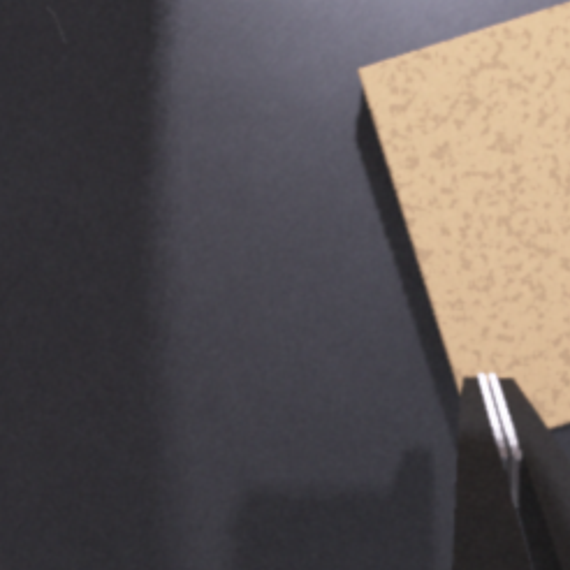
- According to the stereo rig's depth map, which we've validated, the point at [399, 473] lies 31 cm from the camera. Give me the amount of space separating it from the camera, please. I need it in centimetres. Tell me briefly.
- 31 cm.
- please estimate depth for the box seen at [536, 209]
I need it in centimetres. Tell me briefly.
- 21 cm.
